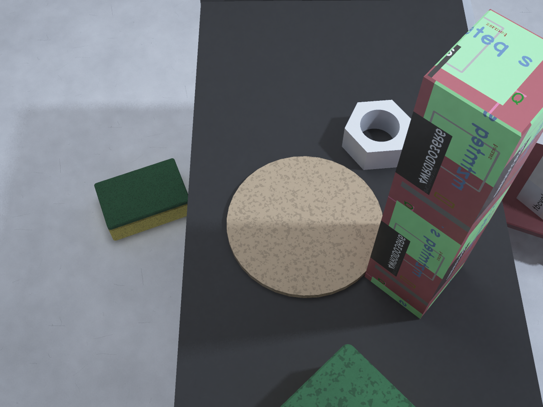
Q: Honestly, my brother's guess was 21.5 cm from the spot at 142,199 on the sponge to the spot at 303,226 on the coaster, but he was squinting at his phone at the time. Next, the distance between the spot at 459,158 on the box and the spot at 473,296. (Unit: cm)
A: 15.5 cm
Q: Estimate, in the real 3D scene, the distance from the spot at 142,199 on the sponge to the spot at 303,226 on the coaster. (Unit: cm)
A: 33 cm
